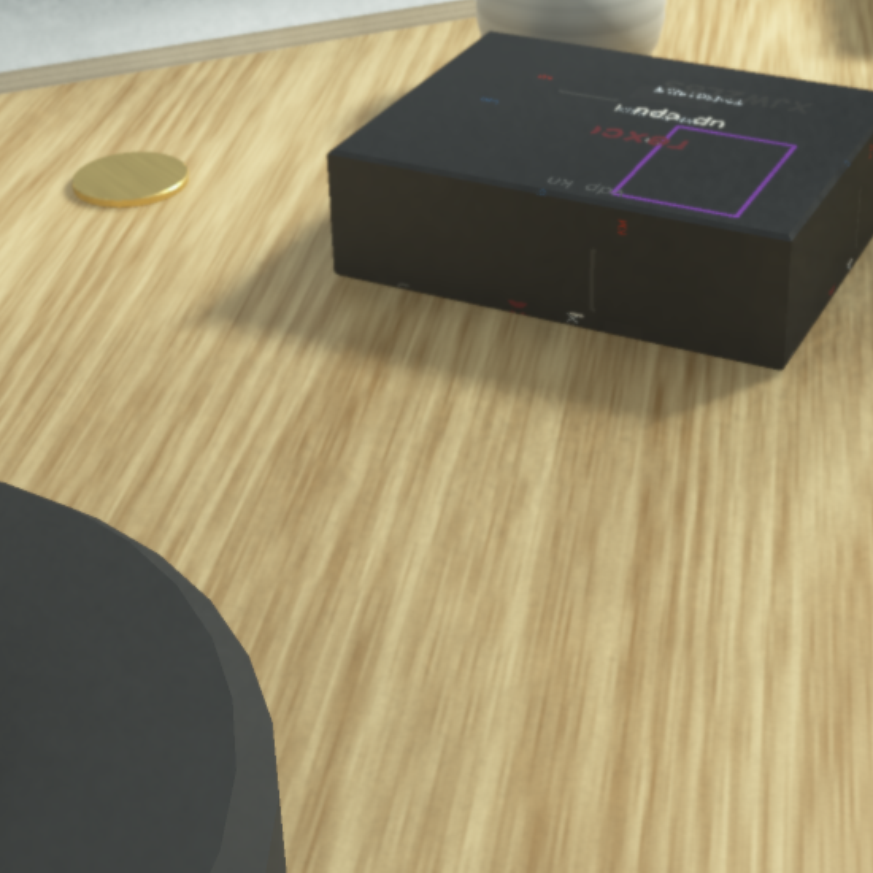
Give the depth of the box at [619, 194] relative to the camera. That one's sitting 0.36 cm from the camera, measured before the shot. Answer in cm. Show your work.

0.36 cm can't be right, so I'll go by the picture.
Physical size ≈ 10.5 cm
Edge pixels: (327, 153), (872, 237)
Size in the image = sqrt((872 - 327)^2 + (237 - 153)^2) = 551 px
Focal length ≈ 1930 px
Distance from the camera = focal length * physical size / size in the image = 1930 * 10.5 / 551 = 36.8 cm
